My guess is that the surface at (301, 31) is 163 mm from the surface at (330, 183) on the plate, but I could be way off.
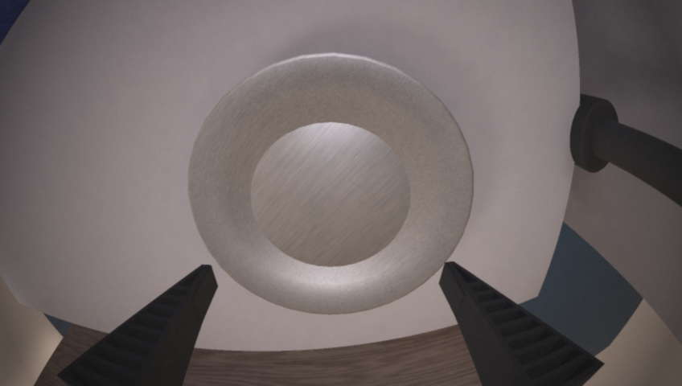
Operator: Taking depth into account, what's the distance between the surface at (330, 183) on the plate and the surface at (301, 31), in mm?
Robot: approximately 128 mm
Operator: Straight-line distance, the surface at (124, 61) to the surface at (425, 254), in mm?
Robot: approximately 354 mm
